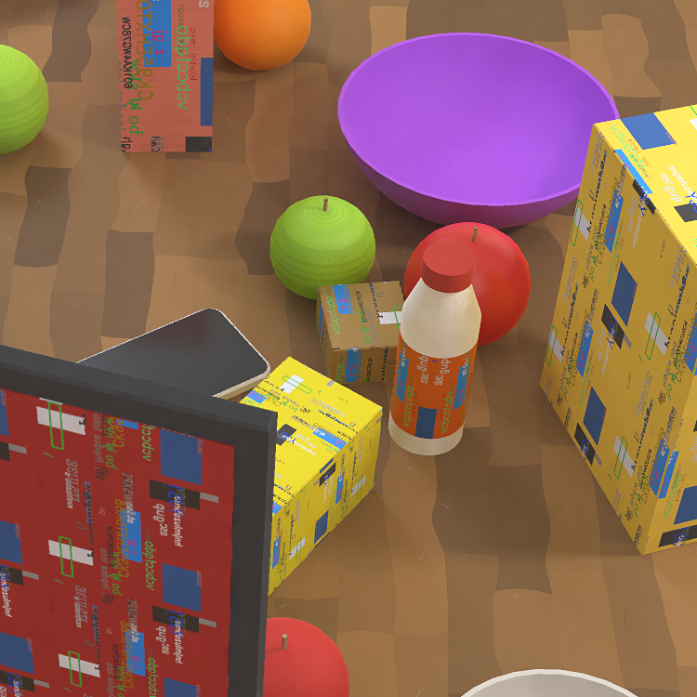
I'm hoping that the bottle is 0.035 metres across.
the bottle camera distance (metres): 1.047
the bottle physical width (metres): 0.045
